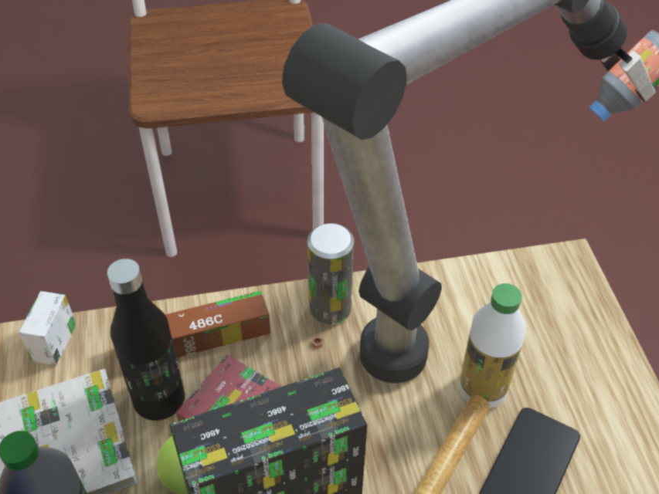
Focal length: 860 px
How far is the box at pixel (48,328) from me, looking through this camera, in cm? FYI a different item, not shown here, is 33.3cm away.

About 98.4cm

